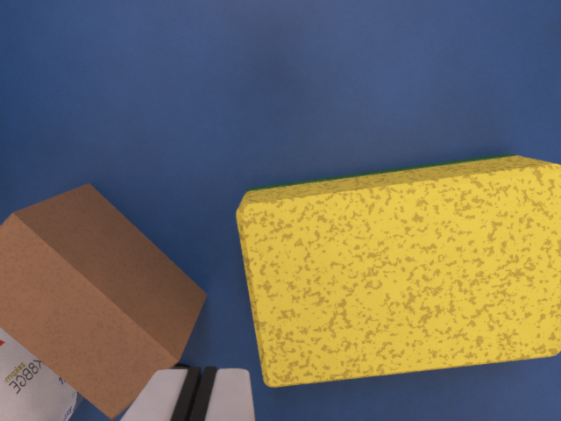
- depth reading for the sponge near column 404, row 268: 5.1 inches
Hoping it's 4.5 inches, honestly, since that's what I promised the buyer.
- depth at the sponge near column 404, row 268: 5.1 inches
